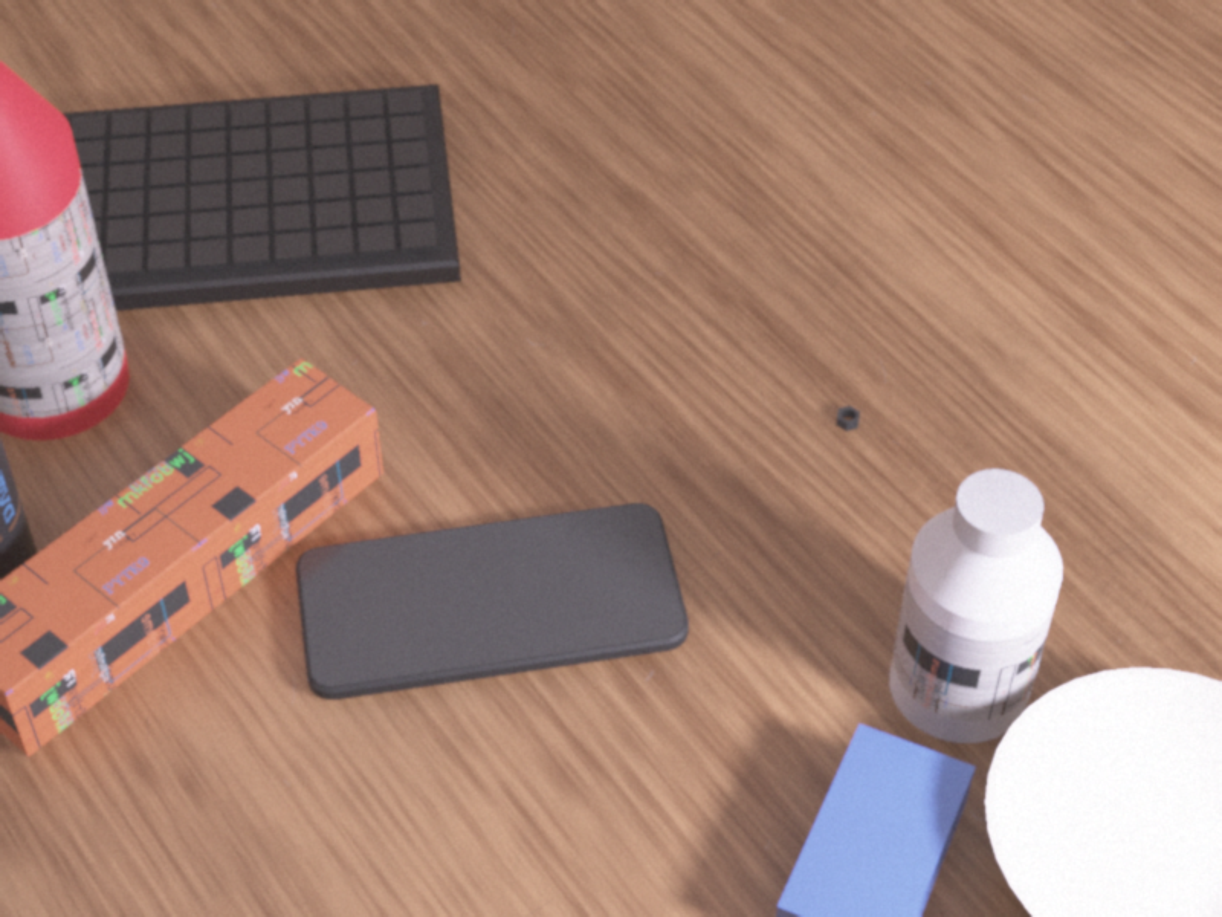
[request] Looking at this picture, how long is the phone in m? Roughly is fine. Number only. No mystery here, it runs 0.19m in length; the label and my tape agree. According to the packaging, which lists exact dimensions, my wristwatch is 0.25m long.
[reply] 0.19
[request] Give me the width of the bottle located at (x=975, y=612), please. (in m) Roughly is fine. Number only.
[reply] 0.07
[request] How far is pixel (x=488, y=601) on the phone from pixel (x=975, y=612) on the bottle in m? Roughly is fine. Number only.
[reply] 0.25
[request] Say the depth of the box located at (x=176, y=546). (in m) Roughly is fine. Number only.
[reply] 1.03
